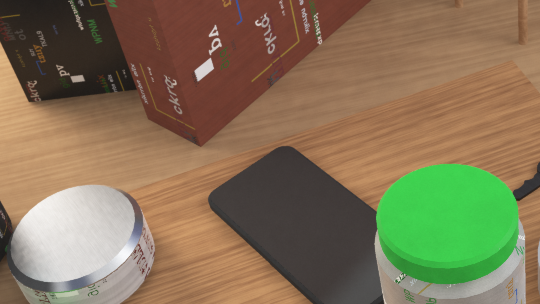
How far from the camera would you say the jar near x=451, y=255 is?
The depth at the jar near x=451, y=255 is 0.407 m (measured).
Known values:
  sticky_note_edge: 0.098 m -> 0.407 m.
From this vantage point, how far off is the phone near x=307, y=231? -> 0.567 m.
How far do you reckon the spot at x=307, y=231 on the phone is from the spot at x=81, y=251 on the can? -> 0.131 m.
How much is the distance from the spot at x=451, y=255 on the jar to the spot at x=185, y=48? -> 0.259 m.
